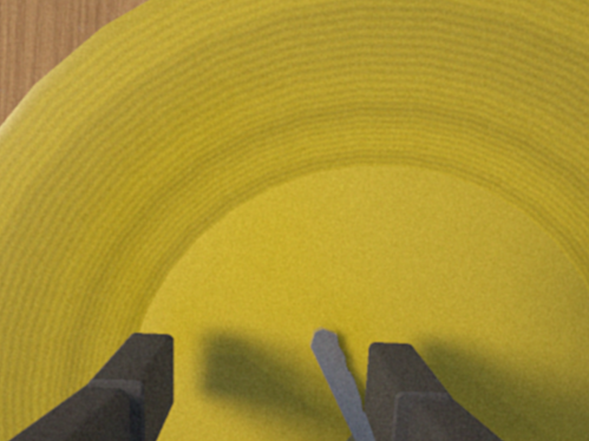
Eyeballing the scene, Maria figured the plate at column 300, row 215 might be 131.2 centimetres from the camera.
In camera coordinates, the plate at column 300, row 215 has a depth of 12.2 centimetres.
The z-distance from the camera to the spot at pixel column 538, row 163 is 12.2 centimetres.
